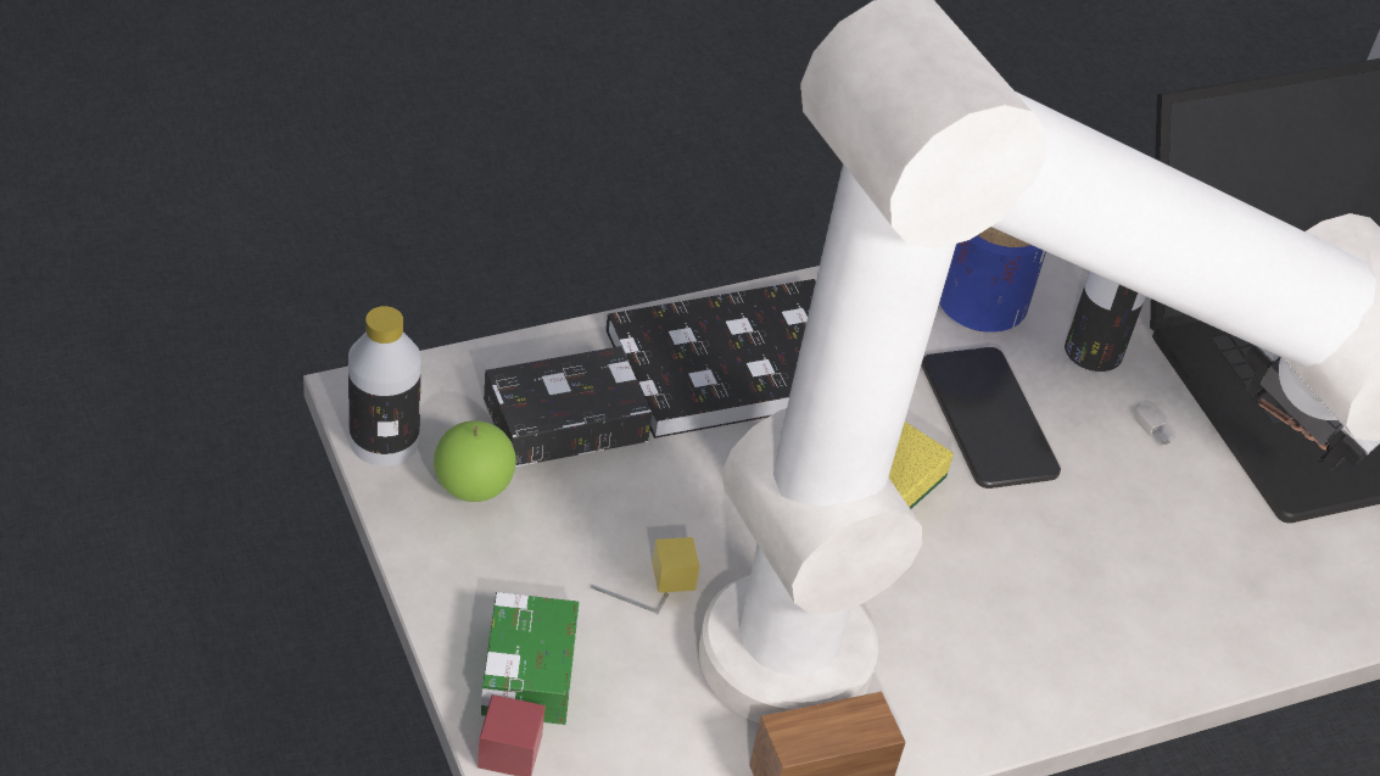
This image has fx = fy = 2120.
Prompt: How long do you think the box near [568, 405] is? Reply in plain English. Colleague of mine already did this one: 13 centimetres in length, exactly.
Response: The span of the box near [568, 405] along its longest direction is 13 centimetres.

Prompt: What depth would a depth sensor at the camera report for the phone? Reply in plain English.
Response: The z-distance from the camera to the phone is 183 centimetres.

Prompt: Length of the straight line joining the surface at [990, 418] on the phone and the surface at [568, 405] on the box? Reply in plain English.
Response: As the crow flies, the surface at [990, 418] on the phone to the surface at [568, 405] on the box is 37 centimetres.

